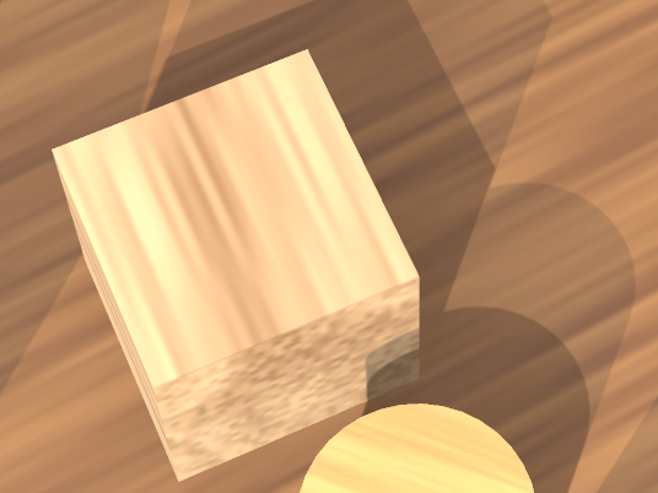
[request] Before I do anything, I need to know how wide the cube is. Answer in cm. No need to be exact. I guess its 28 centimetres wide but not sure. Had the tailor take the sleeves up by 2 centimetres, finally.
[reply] Close to 4 centimetres.
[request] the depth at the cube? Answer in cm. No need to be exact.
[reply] Somewhere near 34 centimetres.
